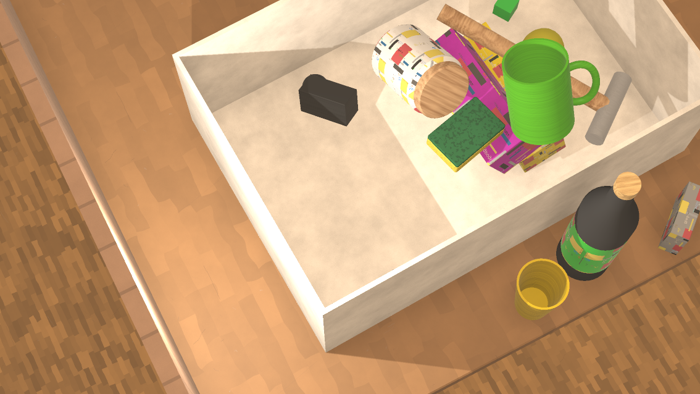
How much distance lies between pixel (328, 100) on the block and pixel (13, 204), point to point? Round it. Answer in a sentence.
It comes to 126 centimeters.

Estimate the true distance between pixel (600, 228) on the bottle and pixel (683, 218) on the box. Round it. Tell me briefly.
Estimated: 20 centimeters.

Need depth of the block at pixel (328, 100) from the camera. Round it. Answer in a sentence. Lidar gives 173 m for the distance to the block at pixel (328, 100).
173 m can't be right. It looks like about 173 centimeters.

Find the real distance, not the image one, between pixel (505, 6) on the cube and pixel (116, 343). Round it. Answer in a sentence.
The distance is about 124 centimeters.

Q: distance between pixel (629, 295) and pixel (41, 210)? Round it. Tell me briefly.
Roughly 130 centimeters.

